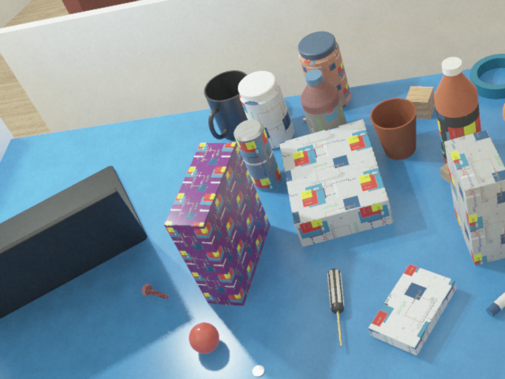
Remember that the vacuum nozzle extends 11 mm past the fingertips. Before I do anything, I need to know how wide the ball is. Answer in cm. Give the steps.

Distance from the camera ≈ 116.0 cm
Edges: (188, 337), (218, 337)
Span in the image = 218 − 188 = 30 px
Focal length ≈ 760 px
True span = distance from the camera × span in the image ÷ focal length = 116.0 × 30 ÷ 760 = 4.6 cm
